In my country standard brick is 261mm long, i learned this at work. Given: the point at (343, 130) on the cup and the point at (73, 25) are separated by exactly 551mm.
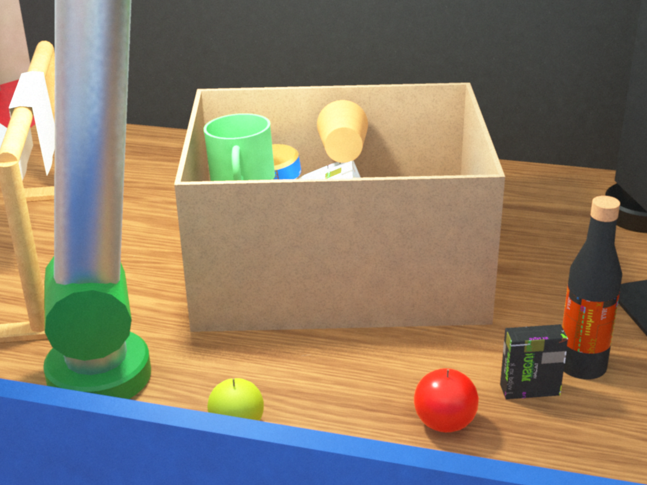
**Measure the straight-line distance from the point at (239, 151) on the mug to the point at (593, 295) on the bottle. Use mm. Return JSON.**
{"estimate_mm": 552}

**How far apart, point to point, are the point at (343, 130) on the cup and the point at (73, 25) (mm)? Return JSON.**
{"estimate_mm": 551}

